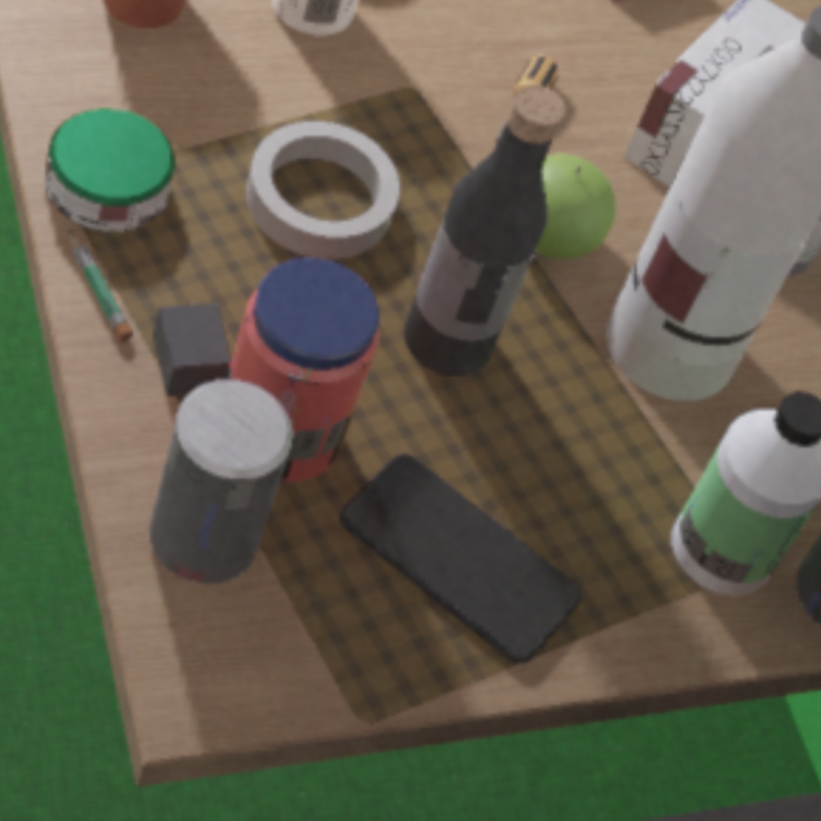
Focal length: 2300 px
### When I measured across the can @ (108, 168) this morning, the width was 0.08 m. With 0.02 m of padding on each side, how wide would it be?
That comes to 0.12 m.

